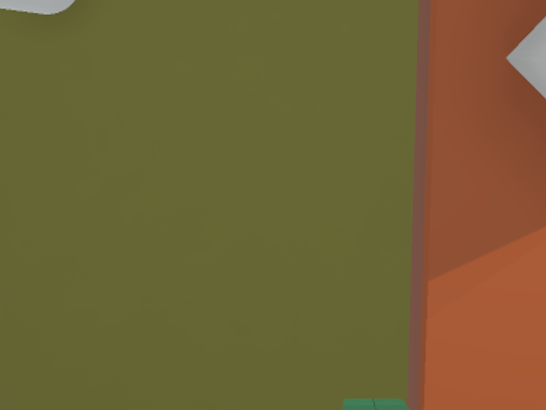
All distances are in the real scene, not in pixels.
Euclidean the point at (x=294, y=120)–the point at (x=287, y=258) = 7.3 inches
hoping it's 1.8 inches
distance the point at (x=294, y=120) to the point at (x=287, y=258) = 7.3 inches
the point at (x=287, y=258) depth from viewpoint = 43 inches
